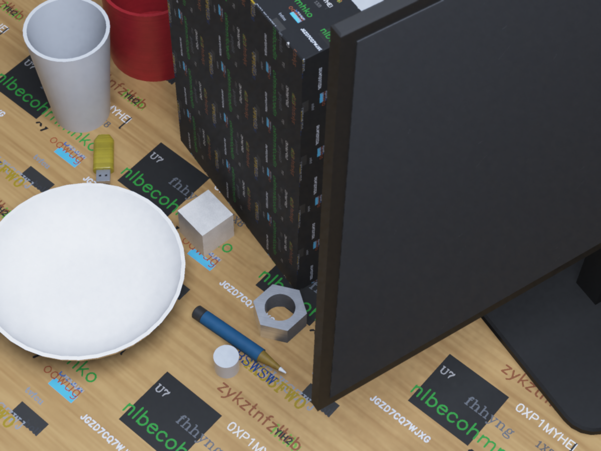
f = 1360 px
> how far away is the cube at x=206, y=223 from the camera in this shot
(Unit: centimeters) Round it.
112 cm
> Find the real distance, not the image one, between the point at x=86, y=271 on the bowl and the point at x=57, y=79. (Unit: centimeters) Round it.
16 cm
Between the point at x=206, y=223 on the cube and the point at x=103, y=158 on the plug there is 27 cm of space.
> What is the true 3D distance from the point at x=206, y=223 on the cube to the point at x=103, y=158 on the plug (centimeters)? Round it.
27 cm
